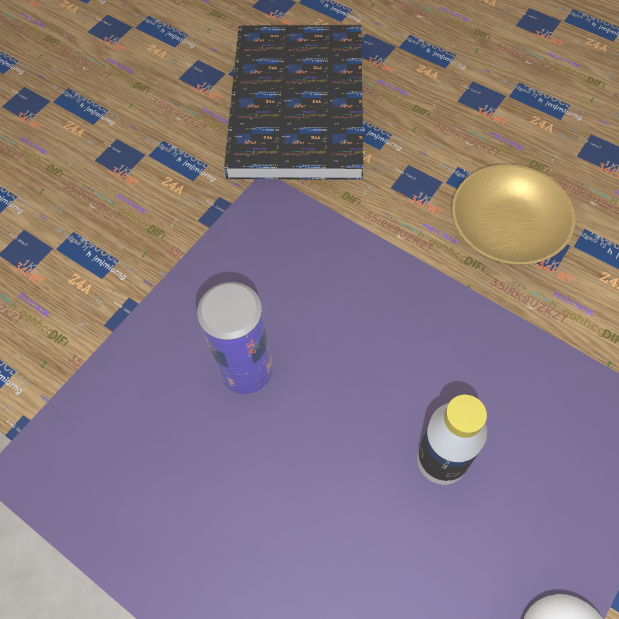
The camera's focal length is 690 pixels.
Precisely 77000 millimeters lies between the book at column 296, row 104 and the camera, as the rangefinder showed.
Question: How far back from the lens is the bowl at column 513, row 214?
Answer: I'd estimate 758 millimeters.

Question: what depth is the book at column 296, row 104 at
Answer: It looks closer to 819 millimeters, so I'd double-check that 77000 millimeters.

